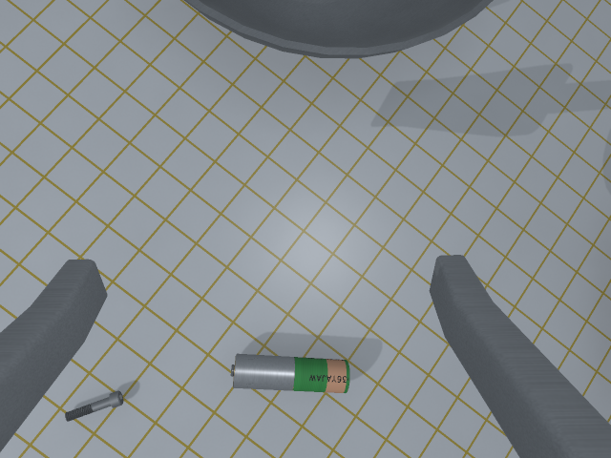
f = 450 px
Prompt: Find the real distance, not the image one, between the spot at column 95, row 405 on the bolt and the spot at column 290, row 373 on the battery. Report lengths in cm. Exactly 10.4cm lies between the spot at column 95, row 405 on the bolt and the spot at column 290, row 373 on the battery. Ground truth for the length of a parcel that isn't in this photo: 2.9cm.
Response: 10.4cm.

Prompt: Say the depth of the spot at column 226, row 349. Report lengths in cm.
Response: About 25.5cm.

